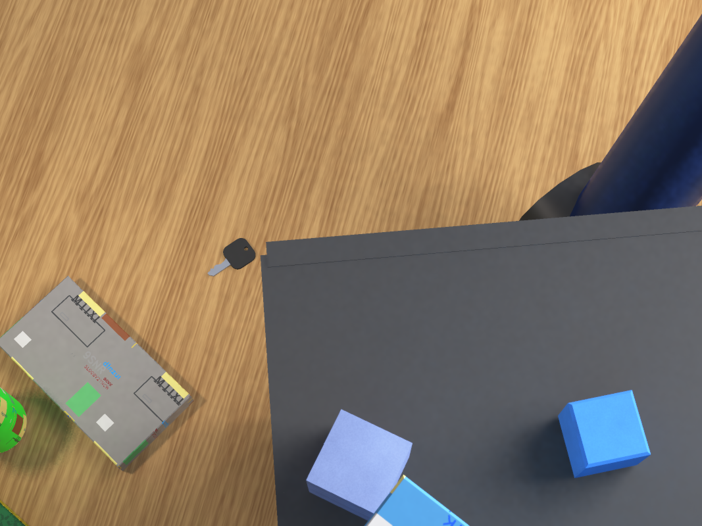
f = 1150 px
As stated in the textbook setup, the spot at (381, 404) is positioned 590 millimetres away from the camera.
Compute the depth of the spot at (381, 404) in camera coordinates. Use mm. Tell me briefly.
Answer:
590 millimetres.
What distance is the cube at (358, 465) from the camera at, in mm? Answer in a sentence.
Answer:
The camera is 542 millimetres from the cube at (358, 465).
